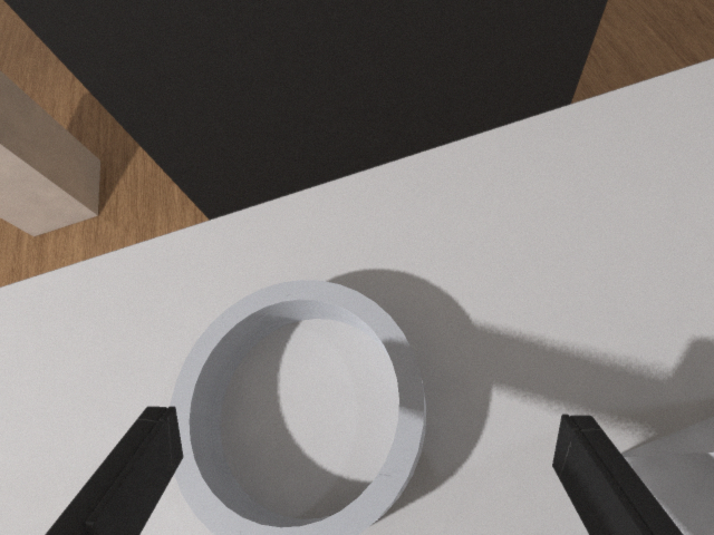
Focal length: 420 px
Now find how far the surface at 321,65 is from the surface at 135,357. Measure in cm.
~38.7cm.
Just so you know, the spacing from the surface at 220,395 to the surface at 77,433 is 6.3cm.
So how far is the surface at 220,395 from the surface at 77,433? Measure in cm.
6.3cm.
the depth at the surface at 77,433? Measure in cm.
~17cm.
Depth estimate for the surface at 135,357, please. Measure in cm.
~18cm.
